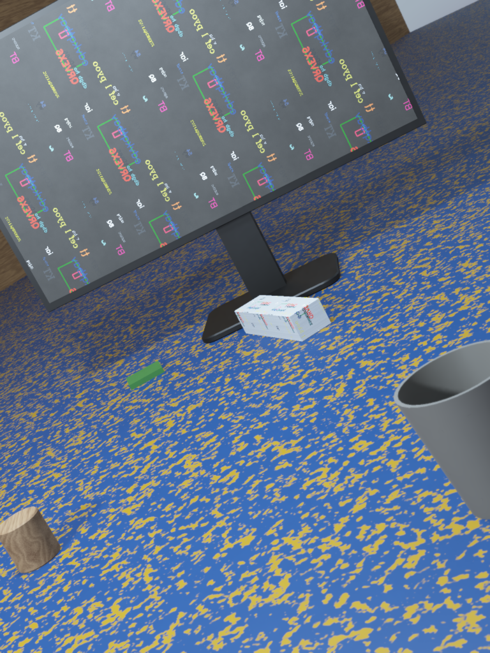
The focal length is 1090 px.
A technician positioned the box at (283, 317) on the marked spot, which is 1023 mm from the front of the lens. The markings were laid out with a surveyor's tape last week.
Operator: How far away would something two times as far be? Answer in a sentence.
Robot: Going by the figure you gave, it's 2046 mm.
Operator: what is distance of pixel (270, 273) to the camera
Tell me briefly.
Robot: Depth: 1229 mm.
